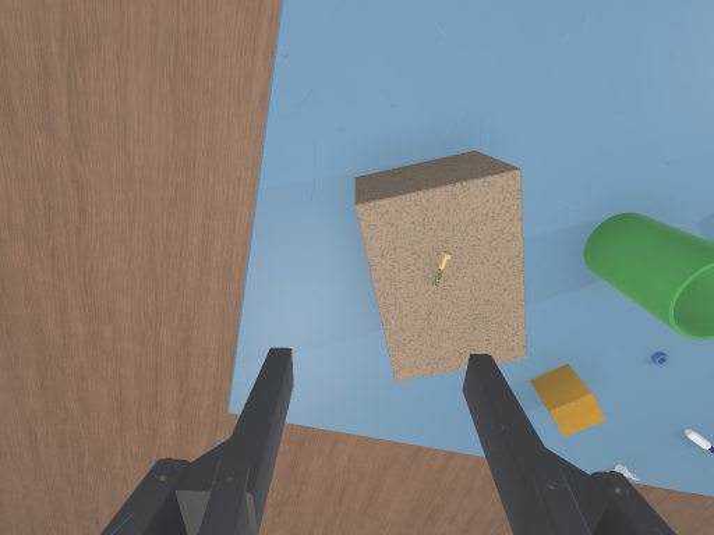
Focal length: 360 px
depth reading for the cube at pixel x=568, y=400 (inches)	14
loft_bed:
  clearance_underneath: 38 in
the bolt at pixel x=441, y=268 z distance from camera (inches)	9
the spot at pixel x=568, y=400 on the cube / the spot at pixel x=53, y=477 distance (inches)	85
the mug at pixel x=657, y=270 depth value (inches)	10
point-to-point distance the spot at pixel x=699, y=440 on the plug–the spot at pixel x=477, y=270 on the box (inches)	17
